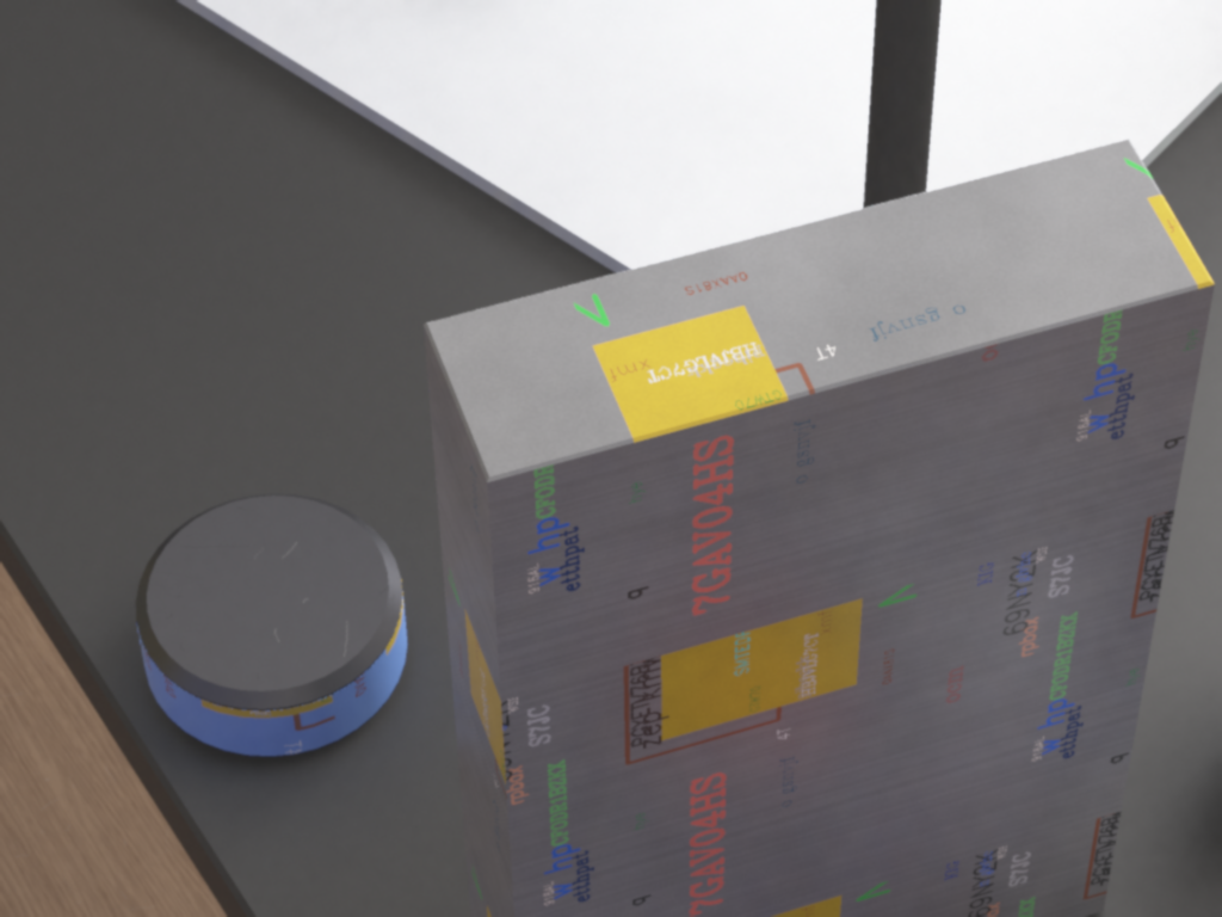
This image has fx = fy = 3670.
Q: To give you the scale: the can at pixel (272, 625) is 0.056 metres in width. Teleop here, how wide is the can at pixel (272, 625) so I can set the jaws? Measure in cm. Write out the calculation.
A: Real size ≈ 5.6 cm (from the question)
There's nothing to calculate: the width is 5.6 cm.
